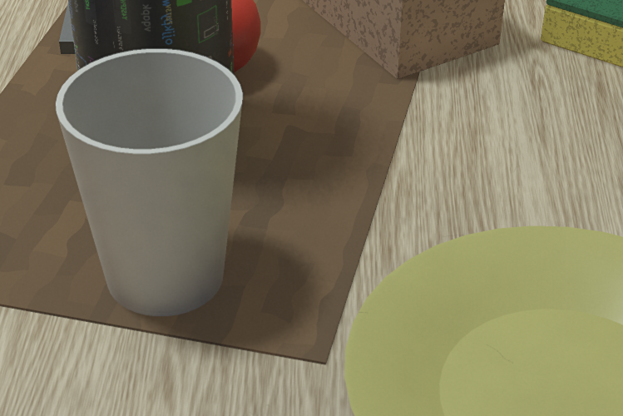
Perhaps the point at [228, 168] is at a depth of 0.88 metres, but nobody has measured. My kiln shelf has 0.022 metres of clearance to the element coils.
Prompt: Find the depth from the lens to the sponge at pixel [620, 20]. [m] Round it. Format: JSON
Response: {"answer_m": 0.8}

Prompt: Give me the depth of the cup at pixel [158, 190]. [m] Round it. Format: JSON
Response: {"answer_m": 0.57}

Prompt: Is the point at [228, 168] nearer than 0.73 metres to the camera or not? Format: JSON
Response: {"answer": true}

